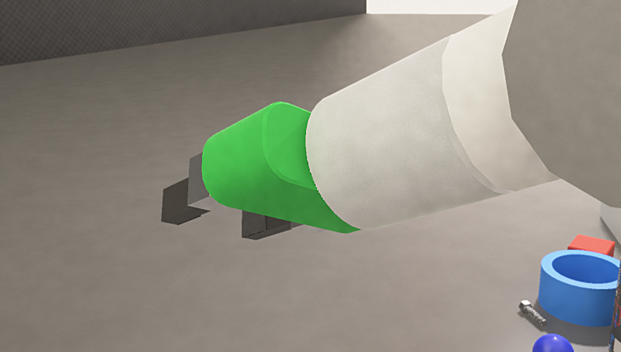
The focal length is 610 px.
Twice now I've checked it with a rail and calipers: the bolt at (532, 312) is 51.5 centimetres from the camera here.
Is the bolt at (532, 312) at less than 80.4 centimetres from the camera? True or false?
True.

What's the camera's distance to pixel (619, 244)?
About 64.6 centimetres.

